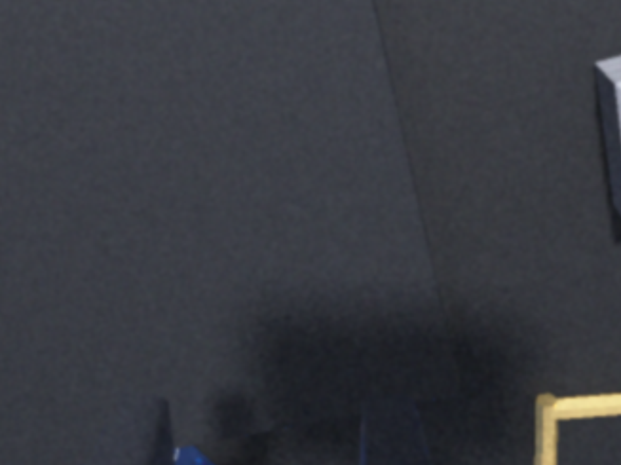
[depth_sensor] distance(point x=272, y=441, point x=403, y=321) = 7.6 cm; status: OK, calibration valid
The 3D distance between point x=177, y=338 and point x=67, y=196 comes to 4.3 cm.
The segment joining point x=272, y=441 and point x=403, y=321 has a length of 7.6 cm.
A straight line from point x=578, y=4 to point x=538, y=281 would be 7.3 cm long.
